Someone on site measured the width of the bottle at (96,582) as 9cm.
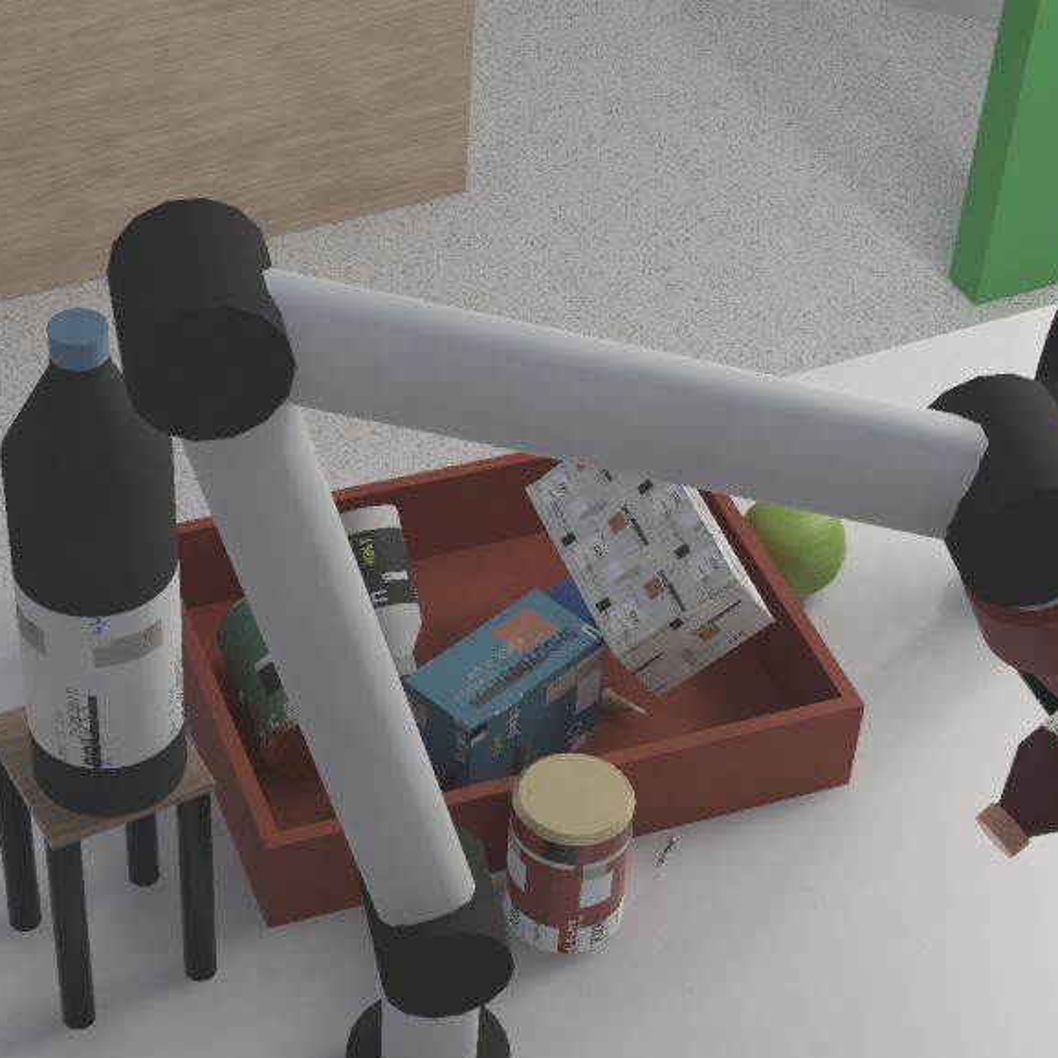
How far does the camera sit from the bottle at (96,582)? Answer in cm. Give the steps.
Actual size ≈ 9.0 cm, as given
Edge pixels: (13, 570), (177, 554)
Size in pixels = √((177 - 13)² + (570 - 554)²) = 165 px
Focal length ≈ 2680 px
Depth = focal length × actual size / size in pixels = 2680 × 9.0 / 165 = 146.2 cm
